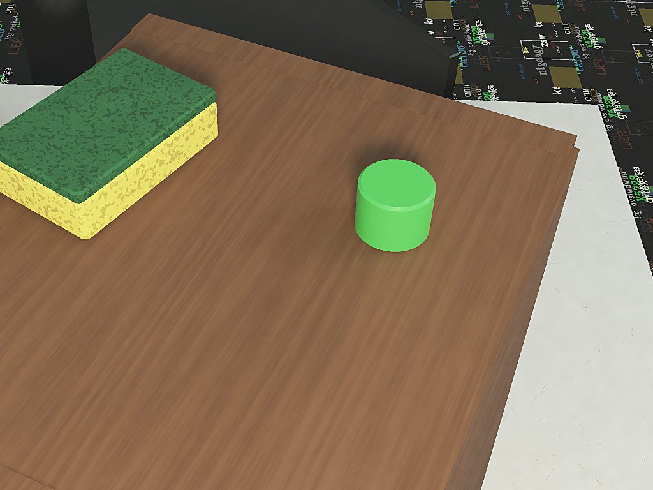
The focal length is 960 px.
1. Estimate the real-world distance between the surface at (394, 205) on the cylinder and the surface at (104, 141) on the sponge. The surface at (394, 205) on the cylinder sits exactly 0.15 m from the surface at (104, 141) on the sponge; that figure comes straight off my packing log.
0.15 m
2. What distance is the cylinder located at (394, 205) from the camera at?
roughly 0.461 m
